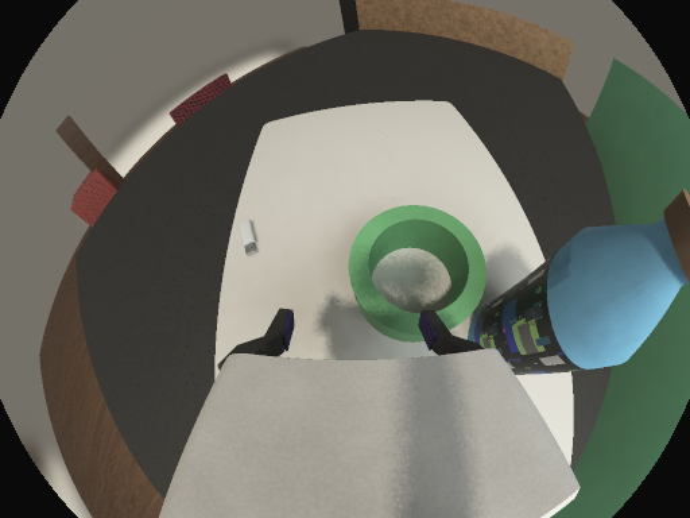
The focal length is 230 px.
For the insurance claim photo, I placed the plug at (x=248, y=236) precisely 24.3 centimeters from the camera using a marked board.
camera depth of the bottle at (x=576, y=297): 5.7 centimeters
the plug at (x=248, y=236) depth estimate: 24.3 centimeters
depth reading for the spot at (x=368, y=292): 15.8 centimeters
